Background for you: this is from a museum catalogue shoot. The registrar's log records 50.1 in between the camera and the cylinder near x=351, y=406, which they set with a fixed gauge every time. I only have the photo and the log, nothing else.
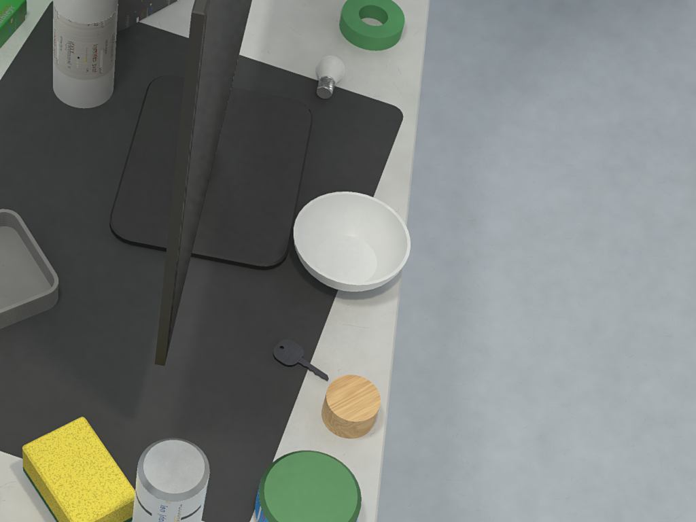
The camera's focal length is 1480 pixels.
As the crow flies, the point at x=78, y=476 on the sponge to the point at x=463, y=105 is 57.2 in.
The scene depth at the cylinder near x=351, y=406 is 50.1 in.
